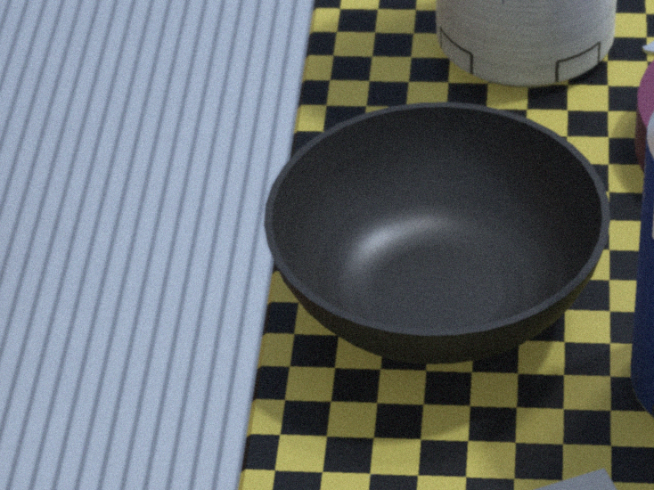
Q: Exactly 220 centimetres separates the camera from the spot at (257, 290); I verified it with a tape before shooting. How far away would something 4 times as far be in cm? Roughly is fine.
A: 880 centimetres.
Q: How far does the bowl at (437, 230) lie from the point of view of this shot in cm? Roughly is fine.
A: Approximately 86 centimetres.
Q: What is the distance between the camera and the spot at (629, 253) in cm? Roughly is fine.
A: Approximately 85 centimetres.
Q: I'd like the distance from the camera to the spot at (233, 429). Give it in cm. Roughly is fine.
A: Approximately 206 centimetres.
